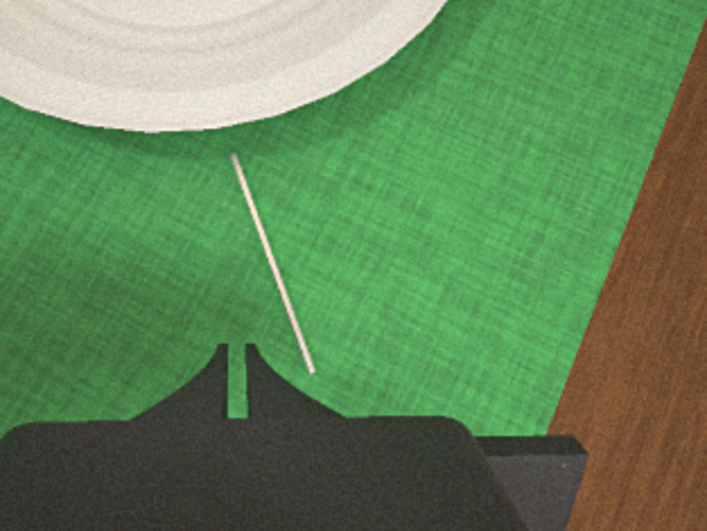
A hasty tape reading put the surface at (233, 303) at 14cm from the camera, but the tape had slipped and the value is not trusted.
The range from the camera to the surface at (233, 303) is 18.5cm.
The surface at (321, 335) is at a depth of 18.9cm.
